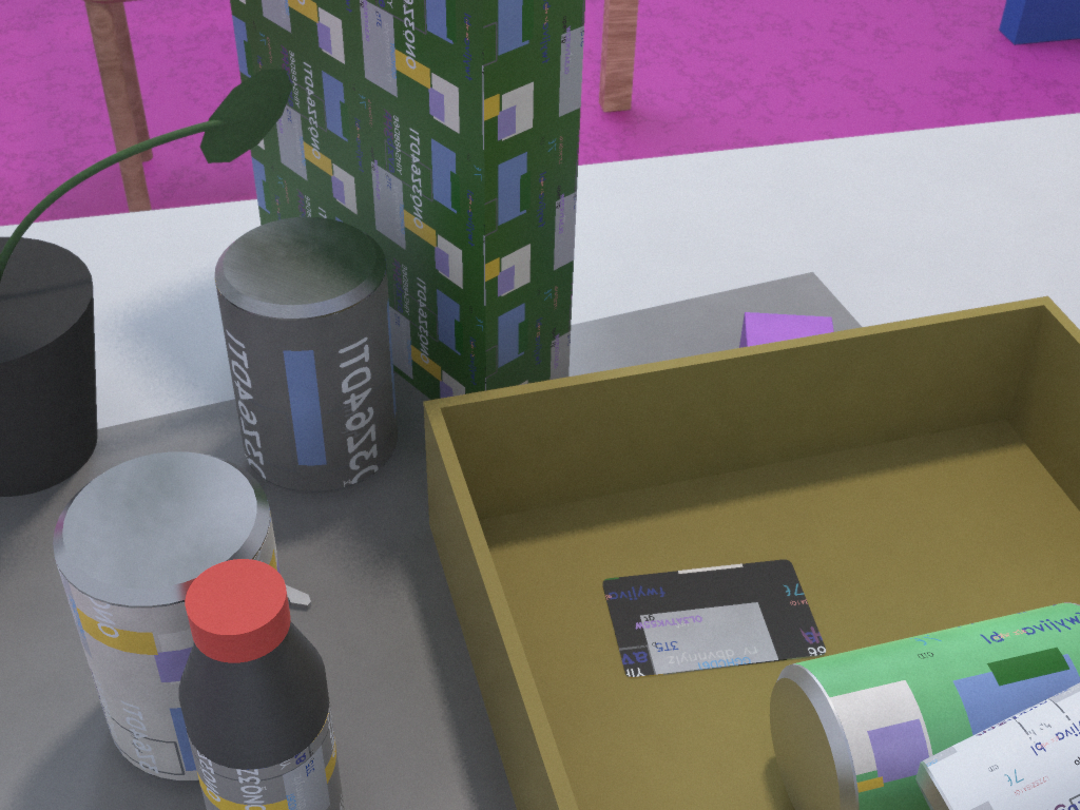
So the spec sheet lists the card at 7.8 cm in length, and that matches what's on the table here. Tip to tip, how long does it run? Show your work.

Actual size = 7.8 cm (given)
No estimate is needed, so the answer is 7.8 cm.
